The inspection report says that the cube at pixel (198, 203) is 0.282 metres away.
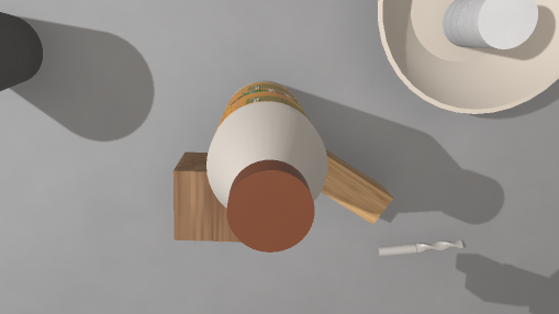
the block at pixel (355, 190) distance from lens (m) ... 0.31
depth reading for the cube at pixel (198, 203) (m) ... 0.282
